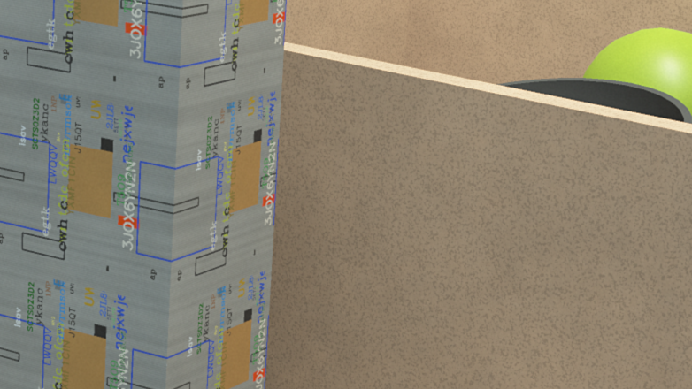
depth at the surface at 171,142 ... 22.9 in
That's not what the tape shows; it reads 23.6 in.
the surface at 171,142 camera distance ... 23.6 in
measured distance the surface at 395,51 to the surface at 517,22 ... 2.9 in
